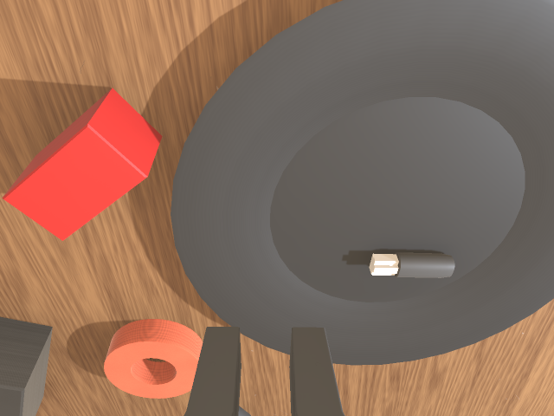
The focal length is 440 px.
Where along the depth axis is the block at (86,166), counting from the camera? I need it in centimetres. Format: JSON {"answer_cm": 19.1}
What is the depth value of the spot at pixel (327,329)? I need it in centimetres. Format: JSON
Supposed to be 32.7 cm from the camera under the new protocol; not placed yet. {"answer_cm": 30.8}
